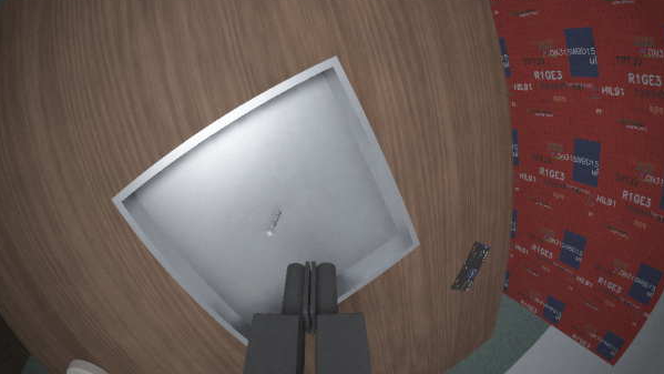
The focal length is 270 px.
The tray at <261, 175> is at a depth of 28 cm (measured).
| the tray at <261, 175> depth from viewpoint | 28 cm |
